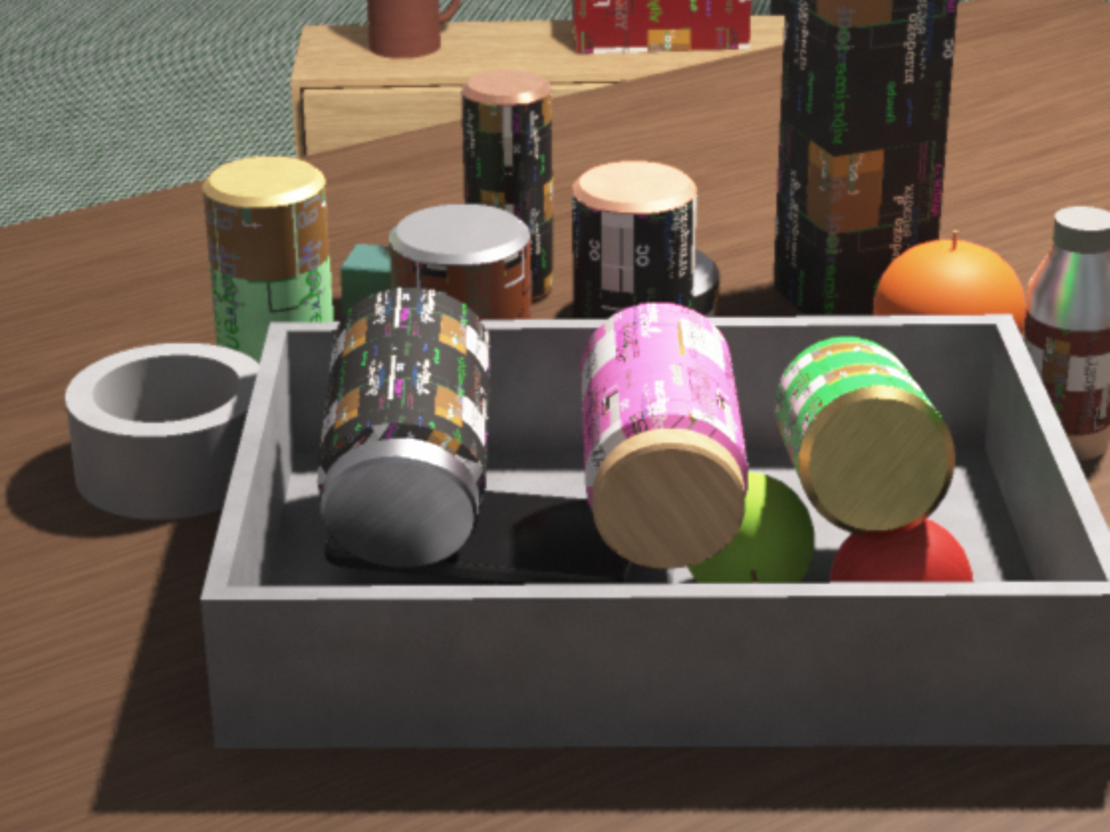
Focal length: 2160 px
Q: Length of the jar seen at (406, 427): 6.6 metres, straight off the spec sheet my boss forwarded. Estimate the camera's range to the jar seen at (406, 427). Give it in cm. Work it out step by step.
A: 6.6 metres can't be right, so I'll go by the picture.
Physical size ≈ 13.5 cm
Edge pixels: (398, 566), (410, 289)
Size in the image = √((410 − 398)² + (566 − 289)²) = 277 px
Distance = focal length × physical size ÷ size in the image = 2160 × 13.5 ÷ 277 = 105.3 cm
